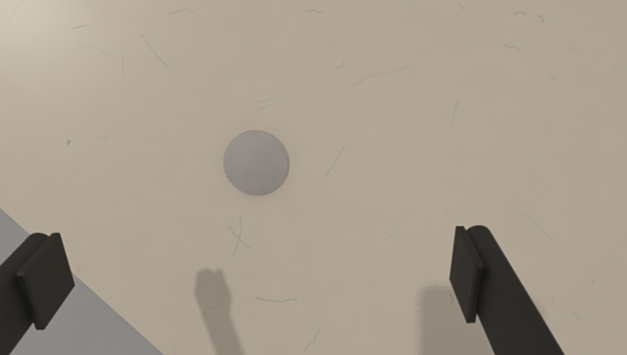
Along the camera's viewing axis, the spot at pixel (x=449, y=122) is 0.205m out.
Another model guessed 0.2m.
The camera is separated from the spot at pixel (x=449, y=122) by 0.205m.
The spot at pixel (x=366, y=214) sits 0.201m from the camera.
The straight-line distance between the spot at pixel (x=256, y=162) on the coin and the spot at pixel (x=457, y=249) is 0.101m.
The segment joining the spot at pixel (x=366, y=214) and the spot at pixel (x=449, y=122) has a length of 0.053m.
